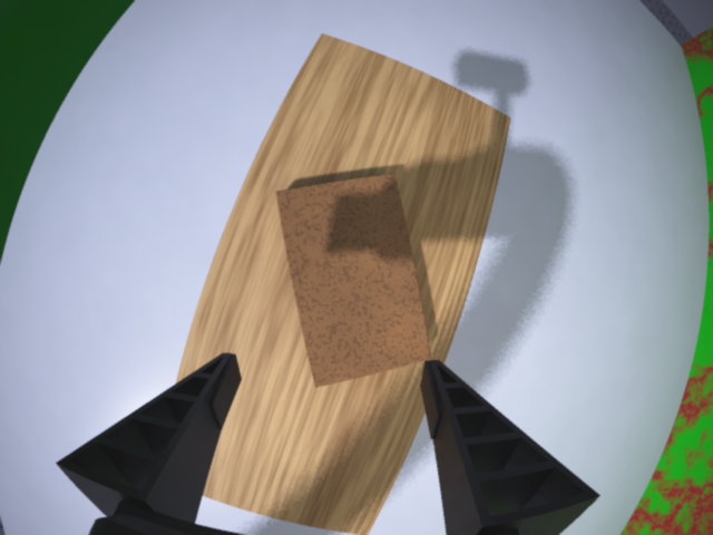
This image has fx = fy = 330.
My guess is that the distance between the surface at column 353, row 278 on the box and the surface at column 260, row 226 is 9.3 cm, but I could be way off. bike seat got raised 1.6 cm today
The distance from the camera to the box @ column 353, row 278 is 22.8 cm.
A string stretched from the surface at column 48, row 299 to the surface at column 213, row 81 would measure 24.4 cm.
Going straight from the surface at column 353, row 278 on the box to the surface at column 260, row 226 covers 8.1 cm.
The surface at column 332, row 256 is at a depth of 22.6 cm.
